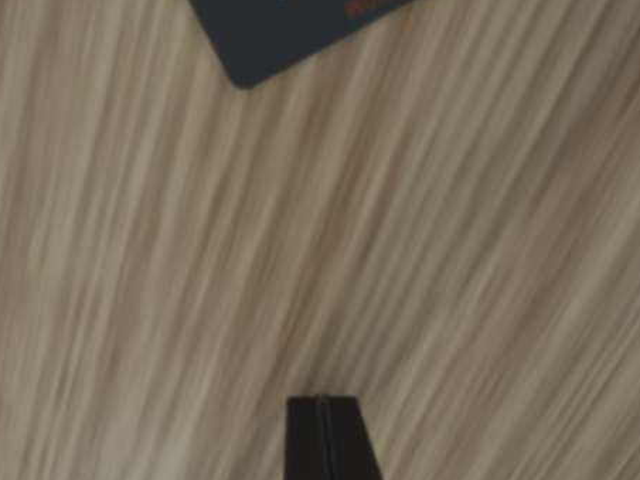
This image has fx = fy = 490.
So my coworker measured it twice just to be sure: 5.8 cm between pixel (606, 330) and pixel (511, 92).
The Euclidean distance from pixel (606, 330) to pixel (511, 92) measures 5.8 cm.
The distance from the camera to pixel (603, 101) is 9.8 cm.
